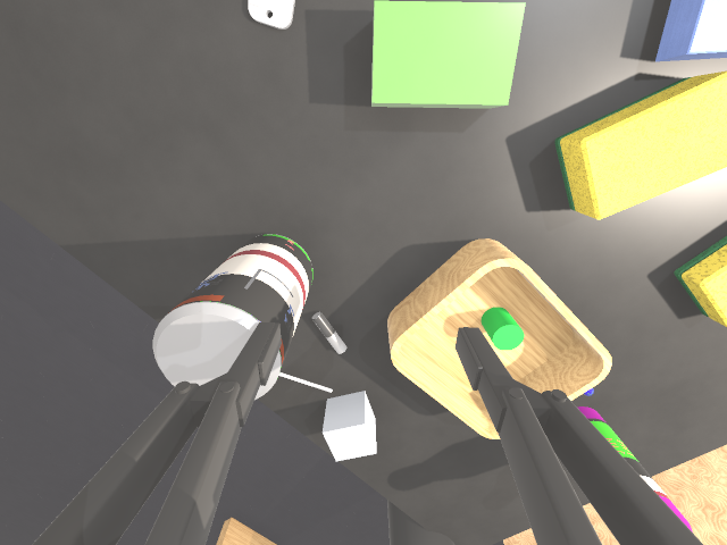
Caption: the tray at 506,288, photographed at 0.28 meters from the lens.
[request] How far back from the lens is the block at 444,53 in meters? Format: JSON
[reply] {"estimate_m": 0.187}
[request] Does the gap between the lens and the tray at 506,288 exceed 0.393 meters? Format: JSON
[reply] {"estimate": false}
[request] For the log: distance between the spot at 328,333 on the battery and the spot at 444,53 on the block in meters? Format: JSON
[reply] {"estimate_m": 0.224}
